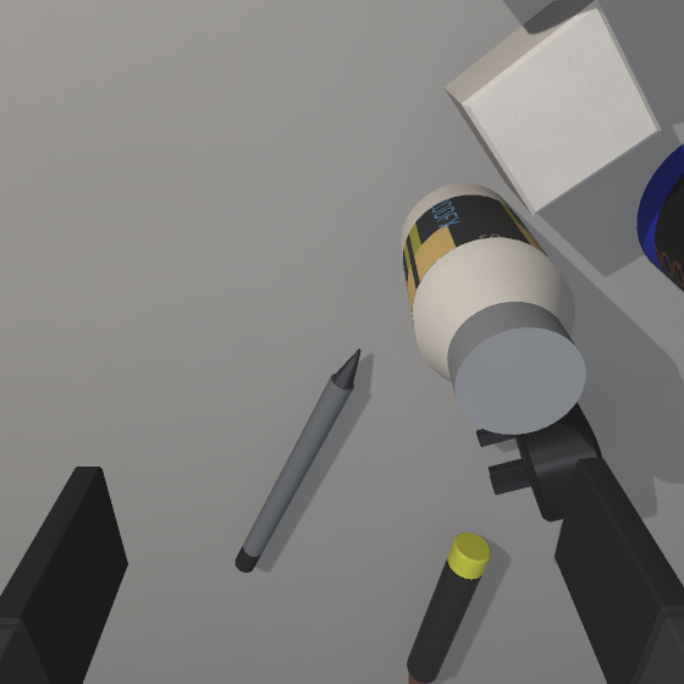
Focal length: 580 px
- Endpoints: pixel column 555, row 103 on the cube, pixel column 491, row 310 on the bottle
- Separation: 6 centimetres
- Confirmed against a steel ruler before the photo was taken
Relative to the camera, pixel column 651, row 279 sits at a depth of 21 centimetres.
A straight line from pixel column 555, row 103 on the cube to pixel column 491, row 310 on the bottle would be 6 centimetres long.
